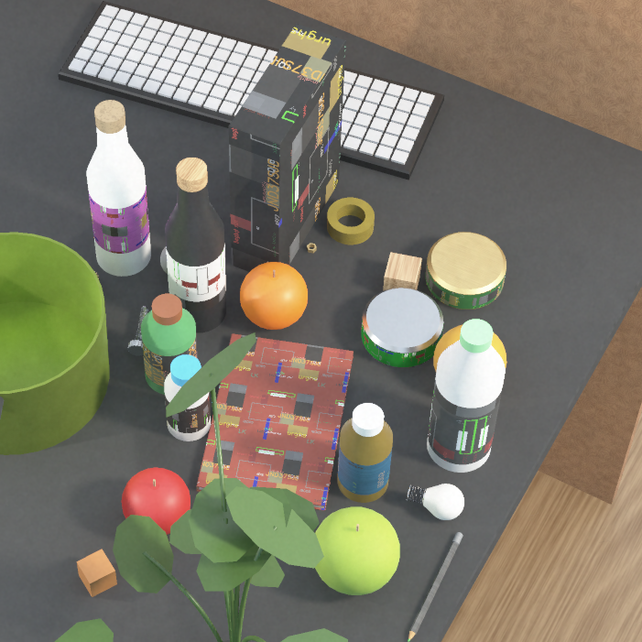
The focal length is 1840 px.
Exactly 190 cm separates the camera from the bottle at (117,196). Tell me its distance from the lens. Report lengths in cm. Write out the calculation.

Distance ≈ 190.0 cm (your figure)
There's nothing to calculate: the depth is 190.0 cm.
